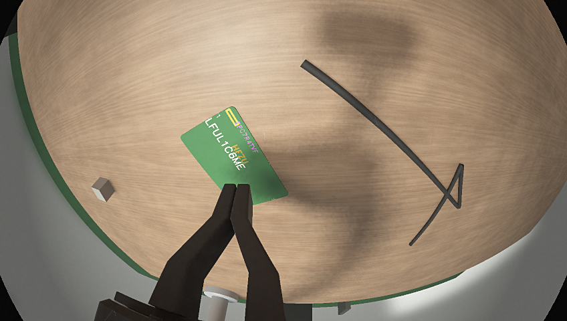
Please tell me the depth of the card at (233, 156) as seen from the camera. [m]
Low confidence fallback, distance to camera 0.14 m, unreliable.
0.138 m.
